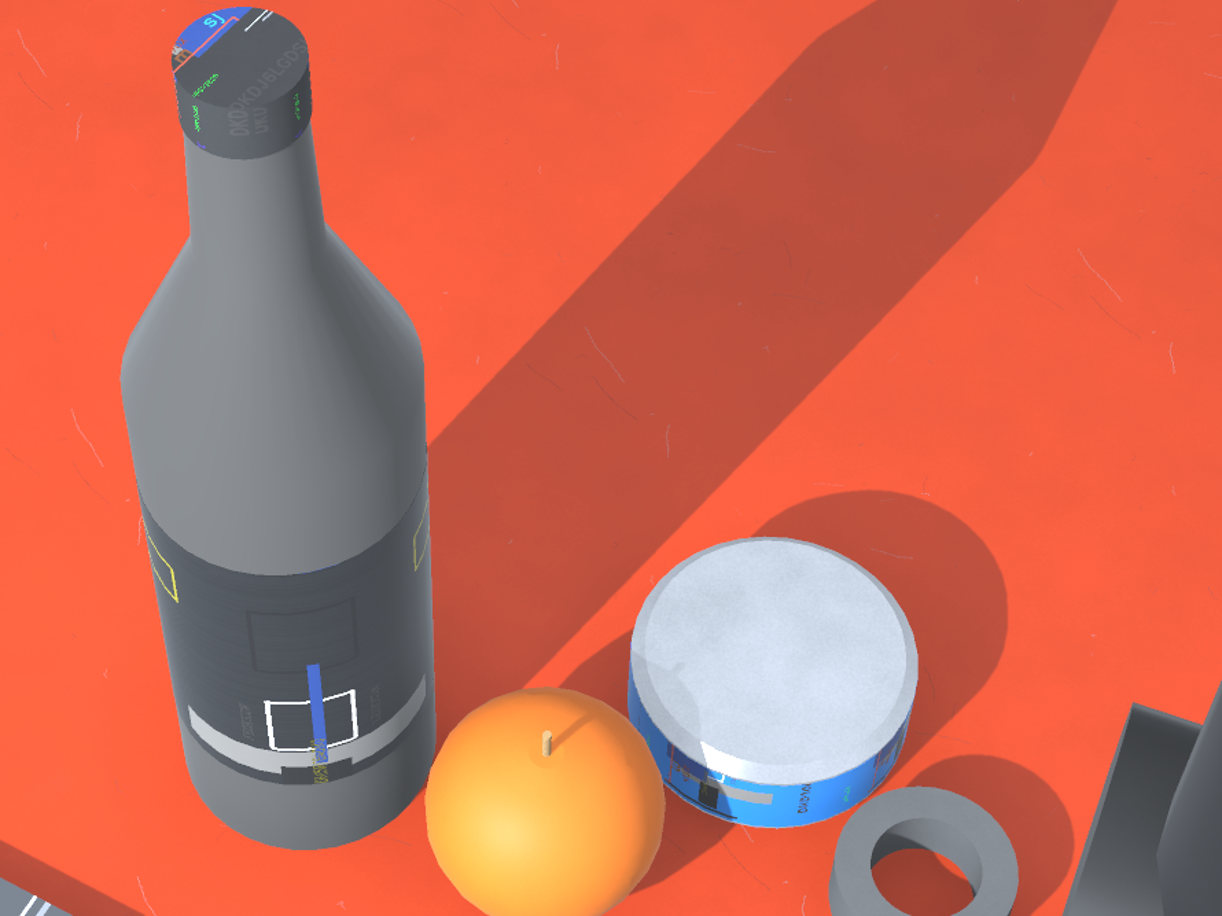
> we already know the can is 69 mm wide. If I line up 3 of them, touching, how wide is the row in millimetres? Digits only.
207
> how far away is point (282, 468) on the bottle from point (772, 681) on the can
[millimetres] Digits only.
173
